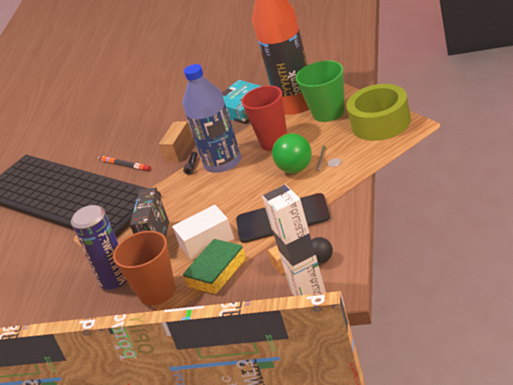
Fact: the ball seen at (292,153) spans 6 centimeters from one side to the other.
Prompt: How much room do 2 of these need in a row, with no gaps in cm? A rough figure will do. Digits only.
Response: 12

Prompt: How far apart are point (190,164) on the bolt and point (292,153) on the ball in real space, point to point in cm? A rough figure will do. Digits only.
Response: 20

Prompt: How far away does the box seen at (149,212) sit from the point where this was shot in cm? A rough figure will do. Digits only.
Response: 151

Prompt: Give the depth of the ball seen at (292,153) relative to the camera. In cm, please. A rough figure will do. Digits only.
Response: 158

